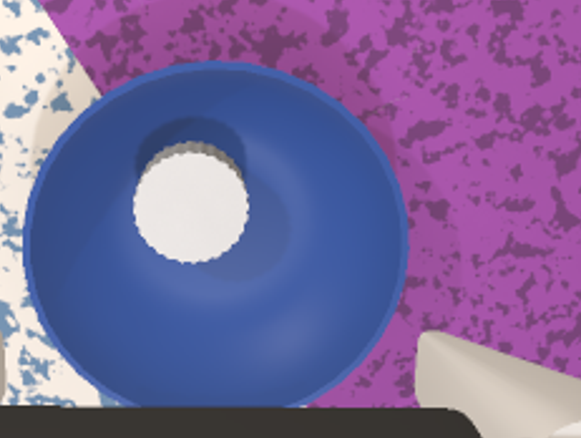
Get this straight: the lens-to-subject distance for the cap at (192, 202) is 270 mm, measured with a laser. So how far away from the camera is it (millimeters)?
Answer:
270 mm
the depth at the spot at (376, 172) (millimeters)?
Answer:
274 mm
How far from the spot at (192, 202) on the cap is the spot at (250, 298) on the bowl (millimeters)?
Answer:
65 mm
